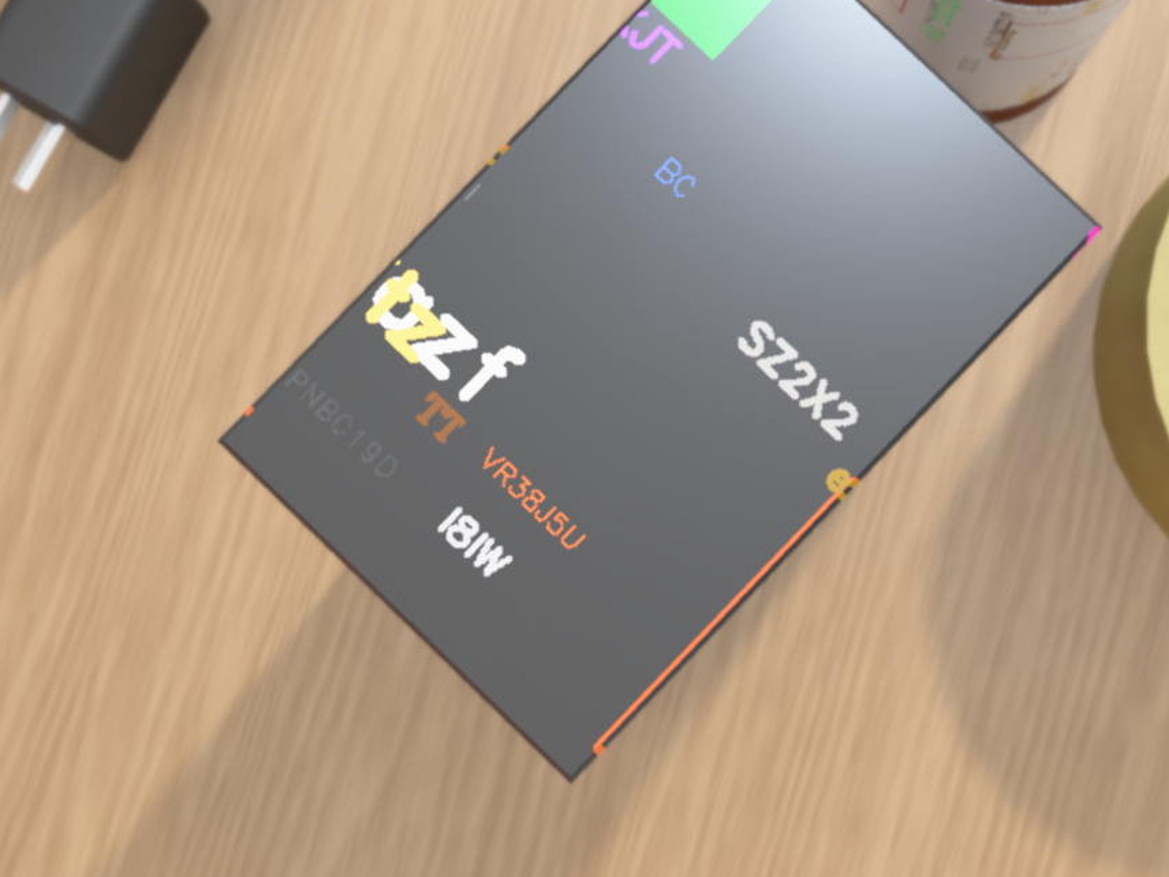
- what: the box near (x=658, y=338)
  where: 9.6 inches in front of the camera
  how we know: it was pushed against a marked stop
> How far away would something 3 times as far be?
28.8 inches
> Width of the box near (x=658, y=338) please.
roughly 2.4 inches
